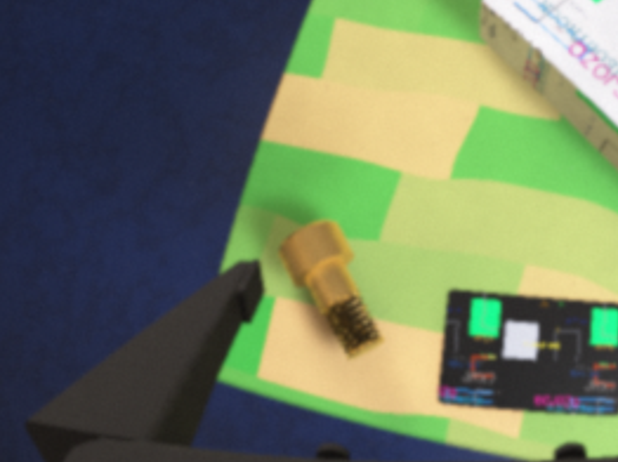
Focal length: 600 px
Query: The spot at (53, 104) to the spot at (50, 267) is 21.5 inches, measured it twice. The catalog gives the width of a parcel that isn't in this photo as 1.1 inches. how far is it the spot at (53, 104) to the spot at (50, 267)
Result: 21.5 inches.
